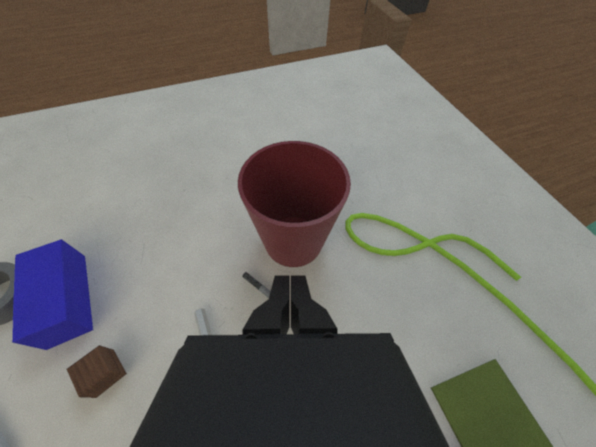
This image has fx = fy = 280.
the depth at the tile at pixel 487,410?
7.9in from the camera.

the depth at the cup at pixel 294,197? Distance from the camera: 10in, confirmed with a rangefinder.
The camera is 10in from the cup at pixel 294,197.

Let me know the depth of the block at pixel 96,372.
7.3in from the camera.

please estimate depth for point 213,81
15.8in from the camera.

